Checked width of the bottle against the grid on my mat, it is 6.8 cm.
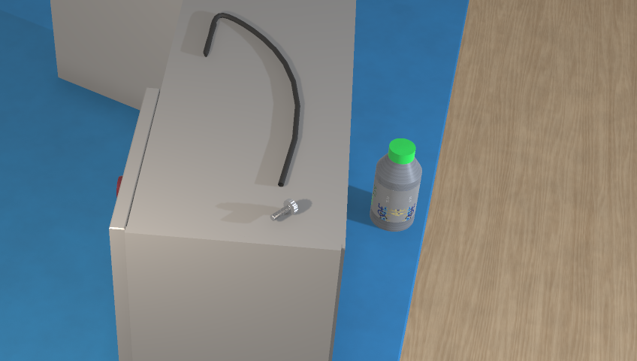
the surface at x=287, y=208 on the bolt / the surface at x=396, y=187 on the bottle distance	40.8 cm.
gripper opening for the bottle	6.8 cm.
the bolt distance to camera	137.4 cm.
